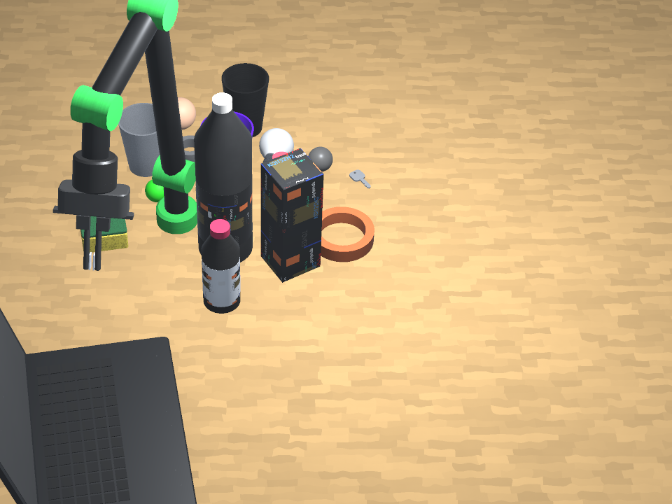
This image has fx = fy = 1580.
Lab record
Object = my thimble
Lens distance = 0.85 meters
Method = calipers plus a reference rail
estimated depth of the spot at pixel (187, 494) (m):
2.21
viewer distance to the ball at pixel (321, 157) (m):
2.67
